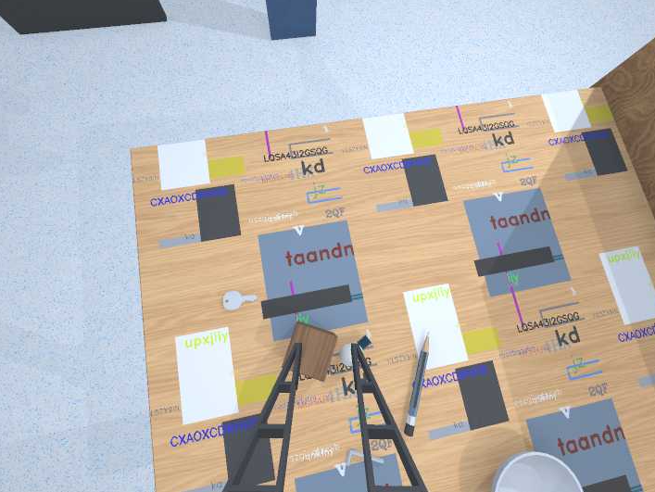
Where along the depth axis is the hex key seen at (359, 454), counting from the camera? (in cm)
35.3 cm

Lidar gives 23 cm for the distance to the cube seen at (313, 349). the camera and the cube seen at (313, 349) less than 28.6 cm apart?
yes

